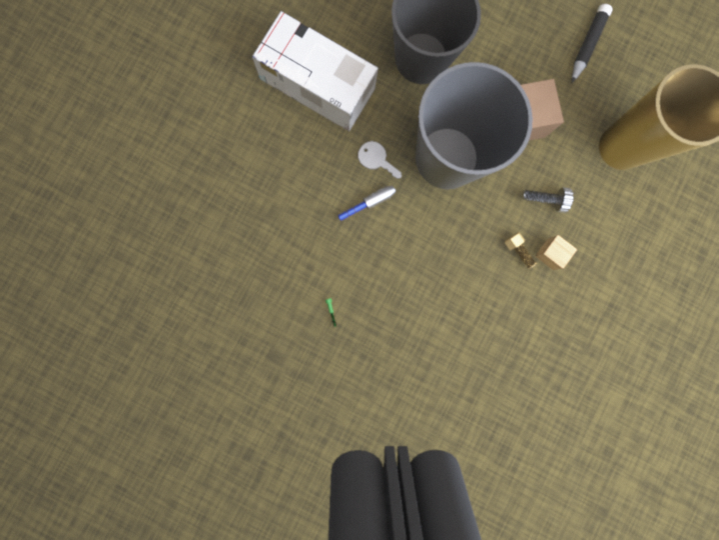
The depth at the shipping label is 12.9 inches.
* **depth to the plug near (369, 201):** 18.8 inches
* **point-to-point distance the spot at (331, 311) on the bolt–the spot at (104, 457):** 9.9 inches
